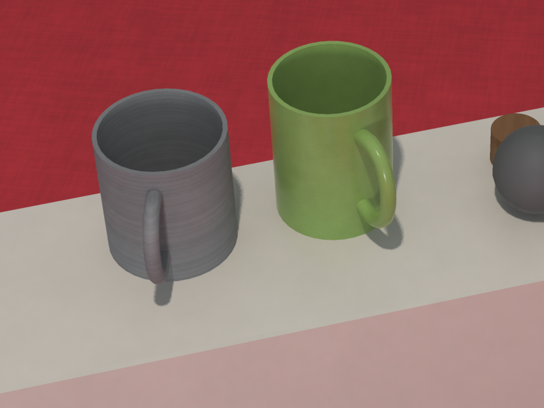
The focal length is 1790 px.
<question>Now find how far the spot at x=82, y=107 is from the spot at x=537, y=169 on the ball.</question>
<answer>About 900 mm.</answer>
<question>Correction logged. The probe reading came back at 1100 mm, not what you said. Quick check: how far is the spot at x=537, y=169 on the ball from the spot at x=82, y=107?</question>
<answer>1100 mm.</answer>
